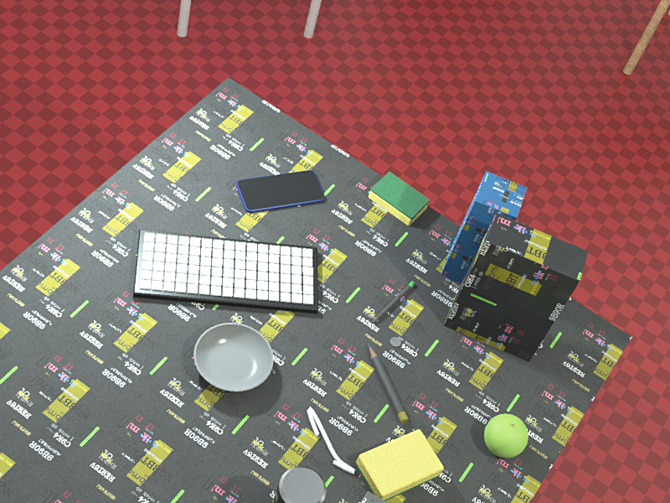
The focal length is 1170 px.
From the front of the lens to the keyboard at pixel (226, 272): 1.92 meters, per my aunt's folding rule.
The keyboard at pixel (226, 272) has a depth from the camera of 1.92 meters.
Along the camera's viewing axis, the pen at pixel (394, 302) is 1.96 meters out.
